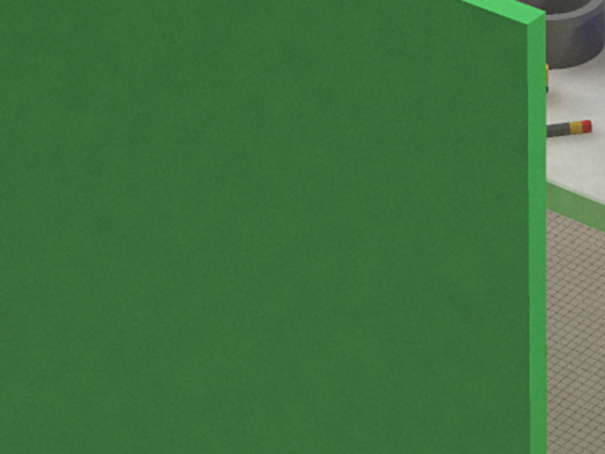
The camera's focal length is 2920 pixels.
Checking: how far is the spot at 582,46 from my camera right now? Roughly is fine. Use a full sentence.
Along the camera's viewing axis, the spot at 582,46 is 2.4 meters out.
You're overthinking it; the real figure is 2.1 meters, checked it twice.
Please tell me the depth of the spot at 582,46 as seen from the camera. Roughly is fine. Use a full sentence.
In camera coordinates, the spot at 582,46 has a depth of 2.1 meters.
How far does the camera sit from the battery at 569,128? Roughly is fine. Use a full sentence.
The camera sees the battery at 569,128 at a depth of 2 meters.
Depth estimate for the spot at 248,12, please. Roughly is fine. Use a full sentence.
The distance from the camera to the spot at 248,12 is 1.8 meters.
